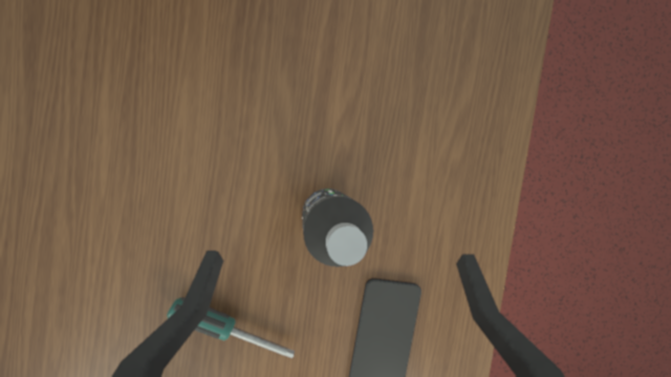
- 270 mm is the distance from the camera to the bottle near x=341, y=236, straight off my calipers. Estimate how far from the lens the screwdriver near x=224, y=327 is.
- About 428 mm
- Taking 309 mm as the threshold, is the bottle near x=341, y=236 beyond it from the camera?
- No
